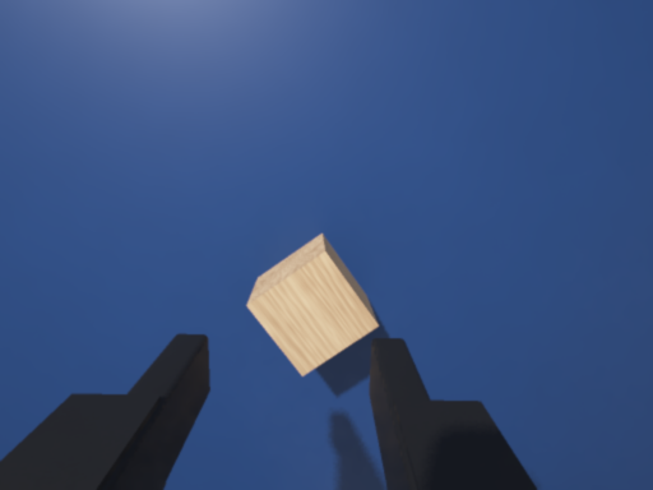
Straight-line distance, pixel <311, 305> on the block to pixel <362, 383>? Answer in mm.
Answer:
100
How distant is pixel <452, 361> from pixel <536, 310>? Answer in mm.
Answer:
67
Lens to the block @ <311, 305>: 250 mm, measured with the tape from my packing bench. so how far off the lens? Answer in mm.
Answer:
250
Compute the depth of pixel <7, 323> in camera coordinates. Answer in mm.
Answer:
303
